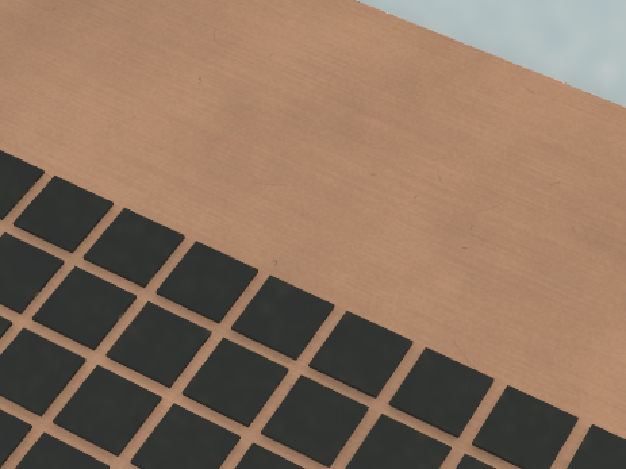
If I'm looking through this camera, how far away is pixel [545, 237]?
The range from the camera to pixel [545, 237] is 37.5 centimetres.

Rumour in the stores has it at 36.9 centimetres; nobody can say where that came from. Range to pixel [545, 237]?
Pixel [545, 237] is at a depth of 37.5 centimetres.

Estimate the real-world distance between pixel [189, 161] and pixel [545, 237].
Measured in 3D, the distance from pixel [189, 161] to pixel [545, 237] is 8.2 centimetres.

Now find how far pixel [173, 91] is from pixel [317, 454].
The distance from pixel [317, 454] to pixel [173, 91] is 10.6 centimetres.

